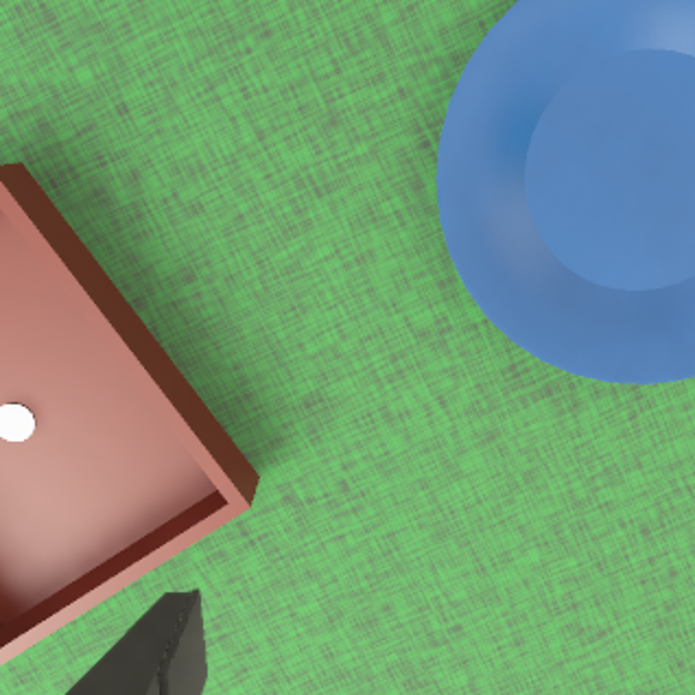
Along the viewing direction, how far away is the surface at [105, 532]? 43.4 cm
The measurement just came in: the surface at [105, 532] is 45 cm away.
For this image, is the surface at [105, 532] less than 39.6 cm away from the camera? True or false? false
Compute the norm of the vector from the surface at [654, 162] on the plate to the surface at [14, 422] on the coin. 34.4 cm
